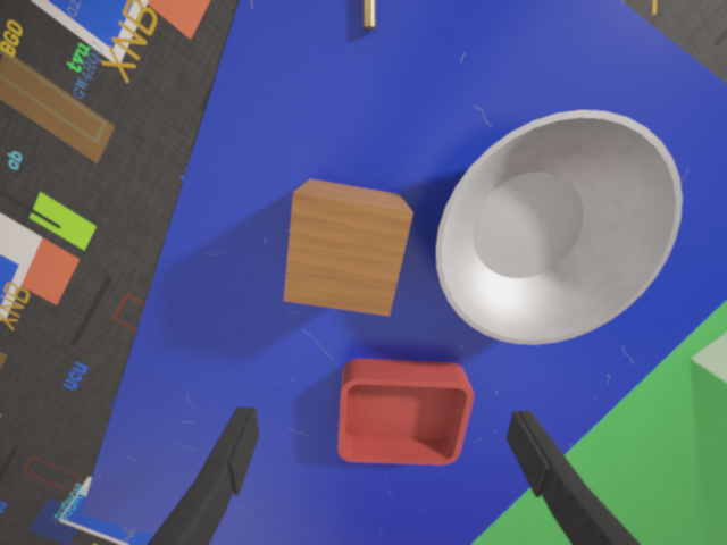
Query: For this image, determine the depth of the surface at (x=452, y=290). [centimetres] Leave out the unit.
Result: 18.2
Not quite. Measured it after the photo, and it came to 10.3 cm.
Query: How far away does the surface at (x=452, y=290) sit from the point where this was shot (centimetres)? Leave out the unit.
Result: 10.3
